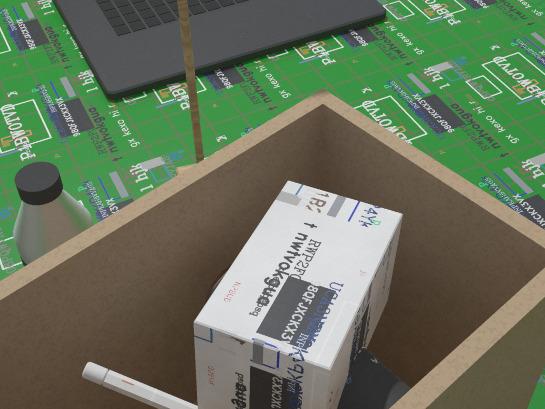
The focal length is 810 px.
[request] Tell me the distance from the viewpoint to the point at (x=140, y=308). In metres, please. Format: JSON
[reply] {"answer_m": 0.507}
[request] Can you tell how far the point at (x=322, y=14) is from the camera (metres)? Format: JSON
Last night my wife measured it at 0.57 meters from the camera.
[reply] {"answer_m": 0.57}
